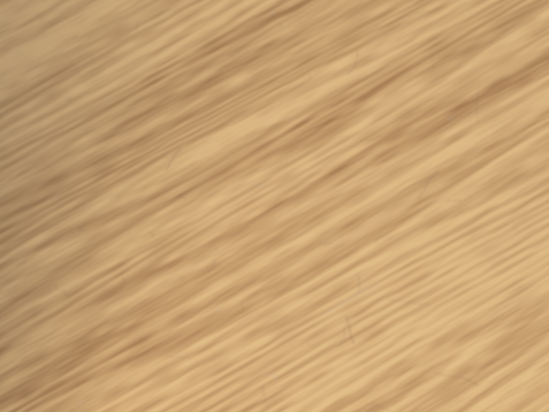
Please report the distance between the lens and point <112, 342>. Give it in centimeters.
74.6 cm
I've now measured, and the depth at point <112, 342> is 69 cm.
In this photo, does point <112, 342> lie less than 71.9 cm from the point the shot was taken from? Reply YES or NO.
YES
